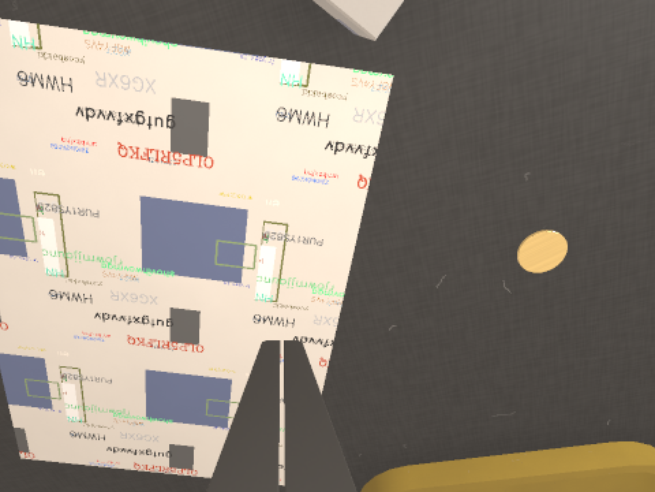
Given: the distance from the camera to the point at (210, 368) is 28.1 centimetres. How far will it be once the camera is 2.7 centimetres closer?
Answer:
25.4 centimetres.
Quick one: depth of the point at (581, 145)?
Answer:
Around 22.7 centimetres.
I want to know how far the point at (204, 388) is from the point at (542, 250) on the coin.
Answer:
Around 22.3 centimetres.
